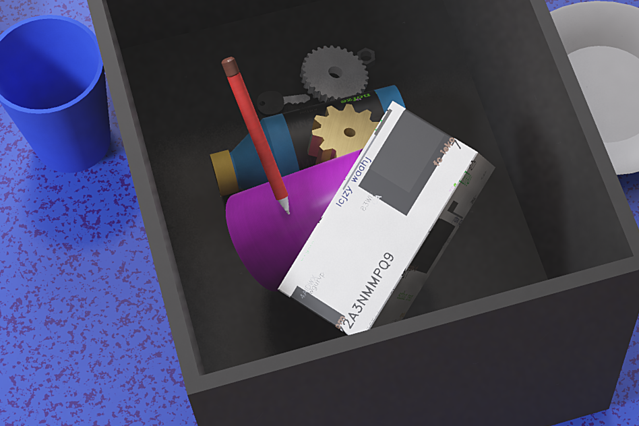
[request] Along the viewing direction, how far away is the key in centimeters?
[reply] 116.6
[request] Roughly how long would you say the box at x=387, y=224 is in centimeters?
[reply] 12.8
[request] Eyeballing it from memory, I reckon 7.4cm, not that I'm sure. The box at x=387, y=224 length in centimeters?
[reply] 12.8
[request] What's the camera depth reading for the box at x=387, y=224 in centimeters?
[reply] 92.6
